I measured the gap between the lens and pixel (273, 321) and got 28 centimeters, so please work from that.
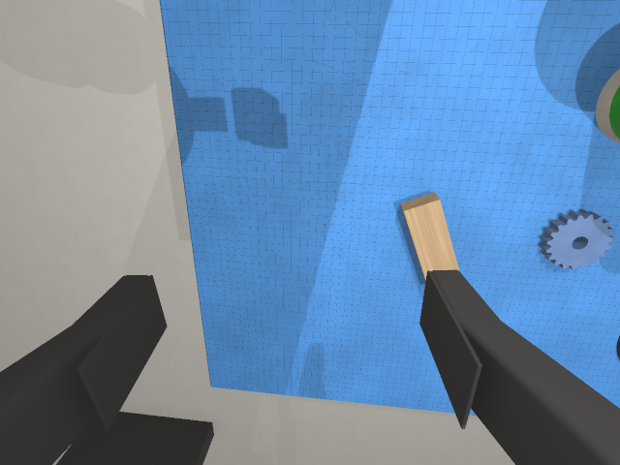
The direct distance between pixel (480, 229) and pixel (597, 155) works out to 8 centimeters.
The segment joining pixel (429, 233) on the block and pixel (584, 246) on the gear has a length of 10 centimeters.
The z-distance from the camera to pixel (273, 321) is 28 centimeters.
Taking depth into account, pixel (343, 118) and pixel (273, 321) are 17 centimeters apart.
